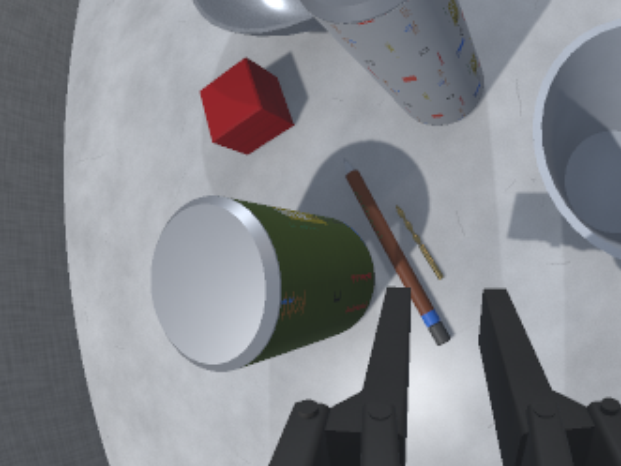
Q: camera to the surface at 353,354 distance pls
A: About 26.9 cm
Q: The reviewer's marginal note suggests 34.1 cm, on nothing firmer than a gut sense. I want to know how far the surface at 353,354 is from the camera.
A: About 26.9 cm
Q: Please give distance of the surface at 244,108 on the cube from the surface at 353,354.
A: About 16.3 cm
